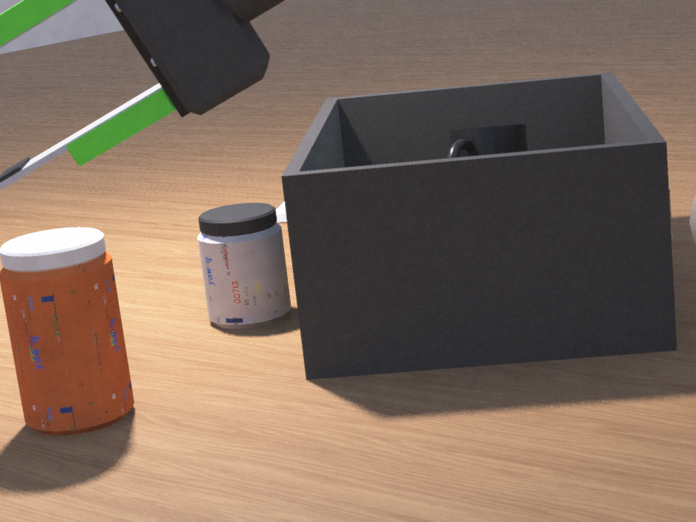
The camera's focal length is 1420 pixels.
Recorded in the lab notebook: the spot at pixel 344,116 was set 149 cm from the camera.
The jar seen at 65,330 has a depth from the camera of 107 cm.
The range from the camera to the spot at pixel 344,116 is 149 cm.
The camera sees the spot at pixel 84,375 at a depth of 108 cm.
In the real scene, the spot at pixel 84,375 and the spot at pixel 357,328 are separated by 22 cm, point to point.
